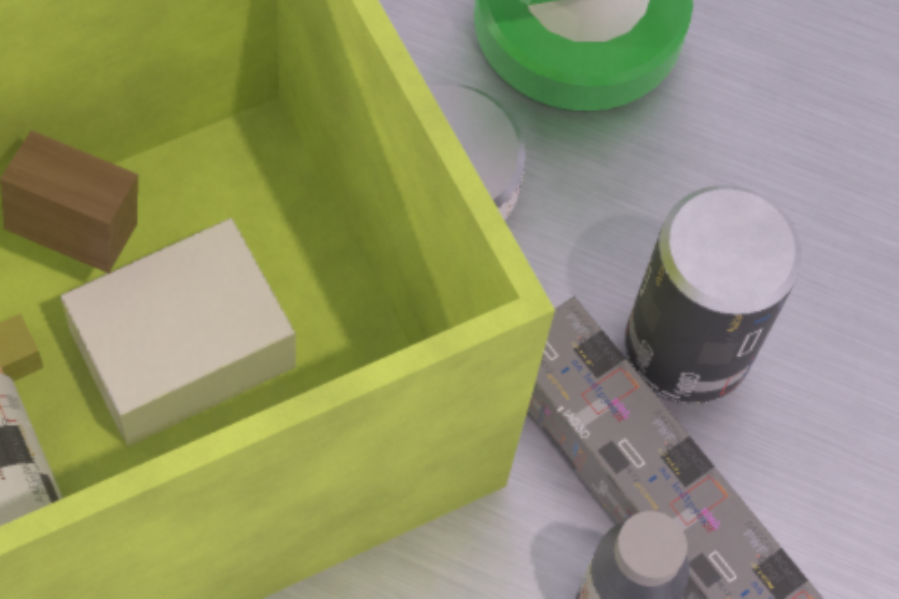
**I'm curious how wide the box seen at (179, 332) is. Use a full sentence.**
For the box seen at (179, 332), the width is 9.6 cm.

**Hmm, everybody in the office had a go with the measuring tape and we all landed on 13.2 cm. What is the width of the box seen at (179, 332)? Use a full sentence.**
Edge to edge, the box seen at (179, 332) spans 13.2 cm.

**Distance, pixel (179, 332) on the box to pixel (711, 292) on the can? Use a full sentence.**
The segment joining pixel (179, 332) on the box and pixel (711, 292) on the can has a length of 35.5 cm.

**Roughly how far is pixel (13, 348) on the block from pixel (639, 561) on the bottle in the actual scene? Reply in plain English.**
Straight-line distance, pixel (13, 348) on the block to pixel (639, 561) on the bottle: 45.5 cm.

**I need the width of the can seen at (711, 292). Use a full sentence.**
Measured across, the can seen at (711, 292) comes to 8.7 cm.

